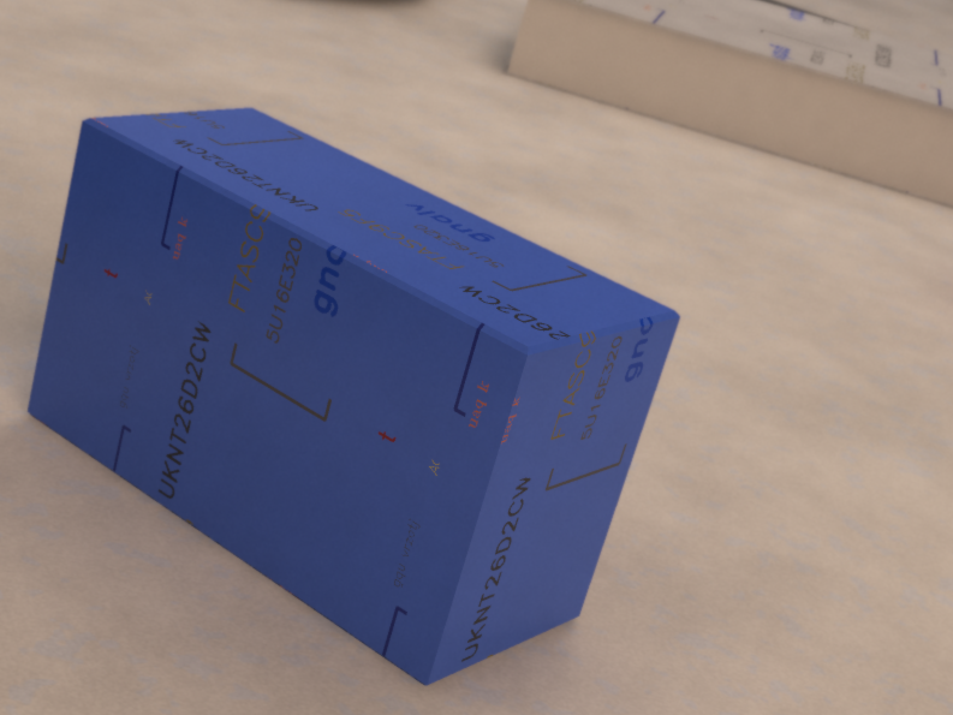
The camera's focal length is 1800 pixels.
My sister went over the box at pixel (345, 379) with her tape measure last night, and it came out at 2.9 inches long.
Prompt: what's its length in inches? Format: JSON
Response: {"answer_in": 2.9}

